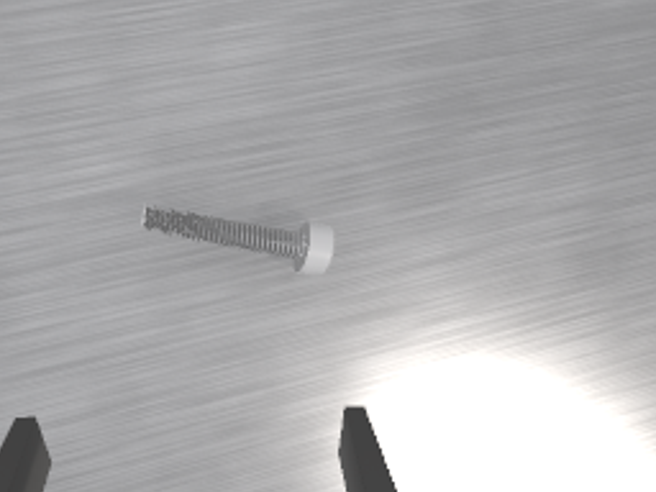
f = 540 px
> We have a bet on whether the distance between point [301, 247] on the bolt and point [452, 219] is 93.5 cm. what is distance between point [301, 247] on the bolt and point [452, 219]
7 cm
